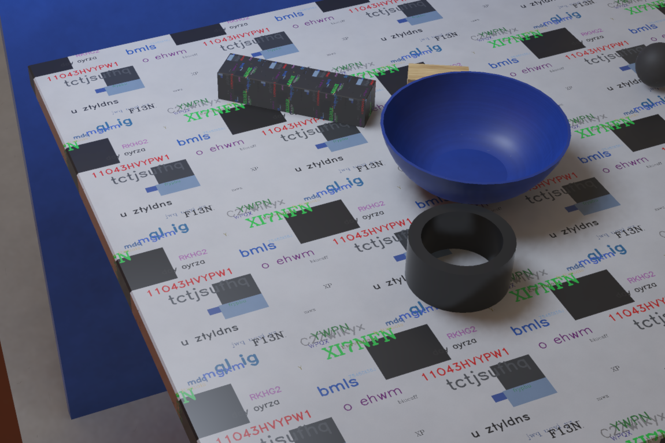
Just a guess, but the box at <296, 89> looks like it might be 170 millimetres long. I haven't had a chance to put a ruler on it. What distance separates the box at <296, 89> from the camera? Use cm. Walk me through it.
True size: about 17.7 cm
Edges: (217, 75), (374, 104)
Size in pixels = sqrt((374 - 217)^2 + (104 - 75)^2) = 160 px
Focal length: about 1250 px
Distance from the camera = focal length * true size / size in pixels = 1250 * 17.7 / 160 = 138.3 cm
